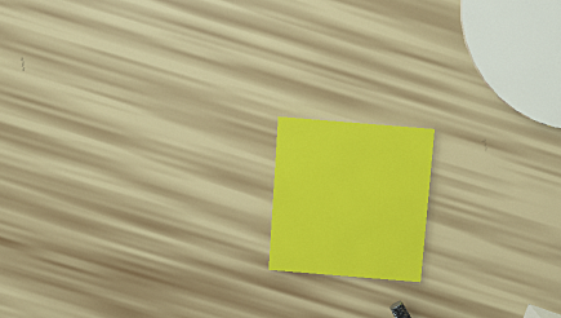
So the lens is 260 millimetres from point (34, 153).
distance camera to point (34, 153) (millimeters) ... 260
